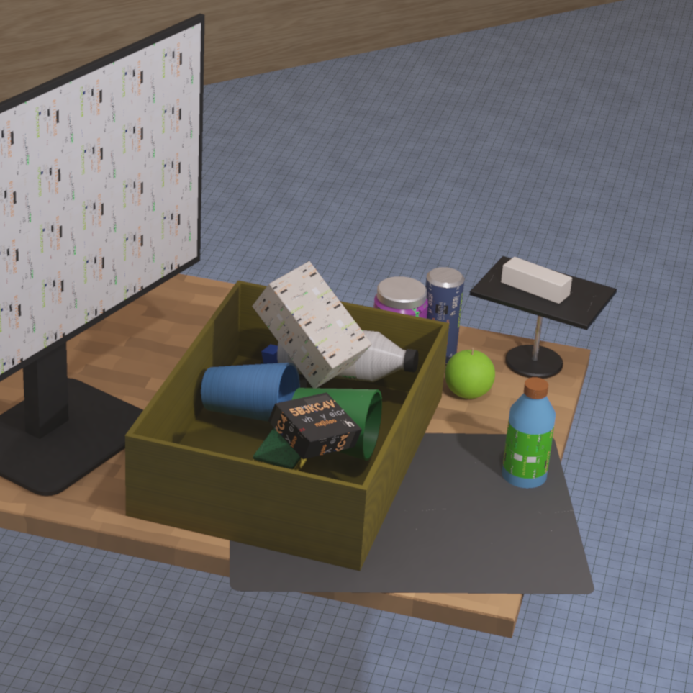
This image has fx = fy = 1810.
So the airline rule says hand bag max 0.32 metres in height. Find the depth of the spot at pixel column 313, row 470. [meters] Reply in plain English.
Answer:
The camera is 2.31 metres from the spot at pixel column 313, row 470.
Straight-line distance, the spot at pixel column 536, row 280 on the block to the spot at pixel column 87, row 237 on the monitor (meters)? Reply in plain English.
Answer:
Close to 0.63 metres.
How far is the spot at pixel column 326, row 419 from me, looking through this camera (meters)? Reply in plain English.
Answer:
Approximately 2.21 metres.
